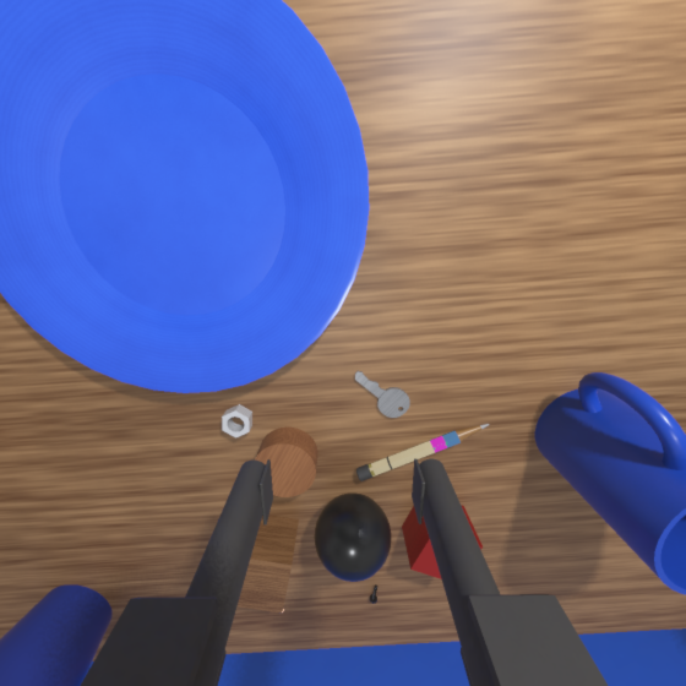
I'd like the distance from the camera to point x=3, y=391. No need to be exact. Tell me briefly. The camera is 24 cm from point x=3, y=391.
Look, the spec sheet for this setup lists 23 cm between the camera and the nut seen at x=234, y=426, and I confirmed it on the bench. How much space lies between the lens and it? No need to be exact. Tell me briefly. I'll go with the given 23 cm.
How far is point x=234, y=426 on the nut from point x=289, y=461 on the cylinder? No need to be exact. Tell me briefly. It comes to 5 cm.
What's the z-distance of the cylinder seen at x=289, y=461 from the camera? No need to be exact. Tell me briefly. Depth: 22 cm.
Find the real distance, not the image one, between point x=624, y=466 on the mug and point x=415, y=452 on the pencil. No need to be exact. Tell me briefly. I get 11 cm.
